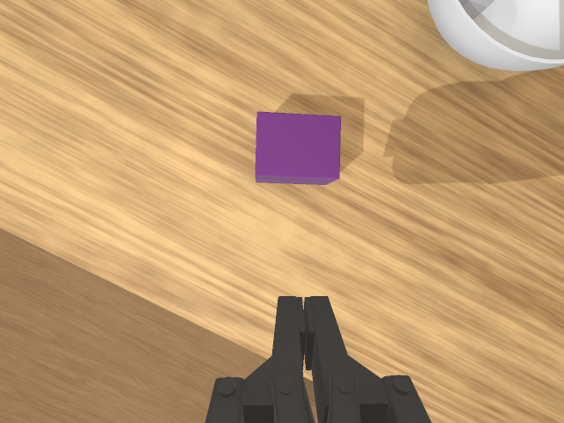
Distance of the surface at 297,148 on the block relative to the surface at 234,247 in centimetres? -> 10.7 centimetres
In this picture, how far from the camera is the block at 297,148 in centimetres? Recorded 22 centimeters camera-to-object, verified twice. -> 22 centimetres
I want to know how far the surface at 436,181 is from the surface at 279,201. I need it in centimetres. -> 15.7 centimetres
